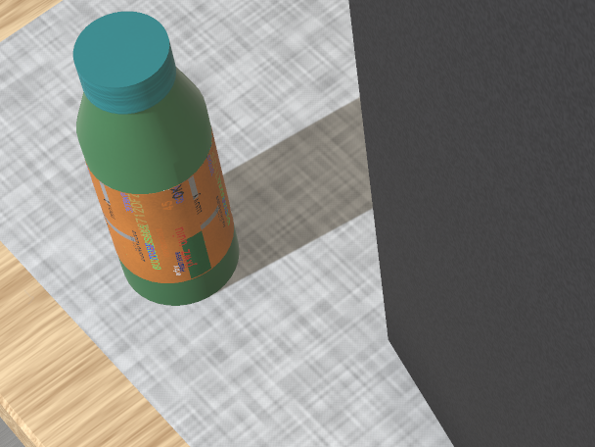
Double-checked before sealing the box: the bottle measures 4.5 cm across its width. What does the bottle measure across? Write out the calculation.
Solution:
Actual span = 4.5 cm (your figure)
Answer: 4.5 cm
